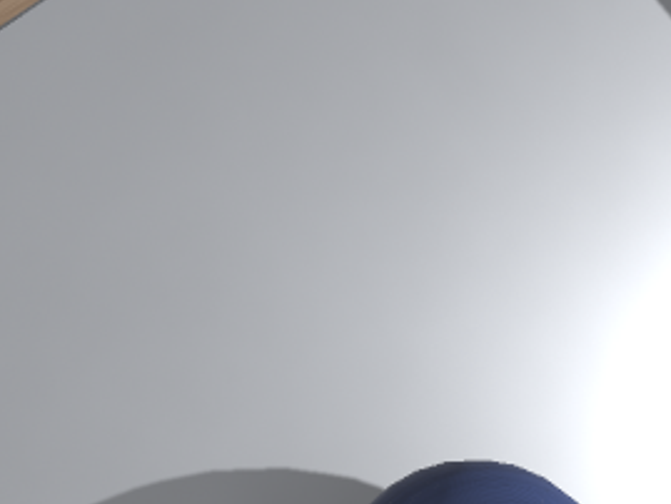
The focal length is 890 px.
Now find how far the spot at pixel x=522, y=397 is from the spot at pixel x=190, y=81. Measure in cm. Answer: 12.5 cm.
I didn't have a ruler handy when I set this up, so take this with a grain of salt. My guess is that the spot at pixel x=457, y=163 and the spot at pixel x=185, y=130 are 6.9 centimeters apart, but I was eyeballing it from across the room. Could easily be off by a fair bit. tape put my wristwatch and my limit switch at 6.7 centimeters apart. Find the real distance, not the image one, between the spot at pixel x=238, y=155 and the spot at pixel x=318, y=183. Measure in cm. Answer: 2.2 cm.
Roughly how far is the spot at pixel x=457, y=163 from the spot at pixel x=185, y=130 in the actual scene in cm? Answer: 7.5 cm.
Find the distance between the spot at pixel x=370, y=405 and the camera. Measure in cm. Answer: 23.5 cm.
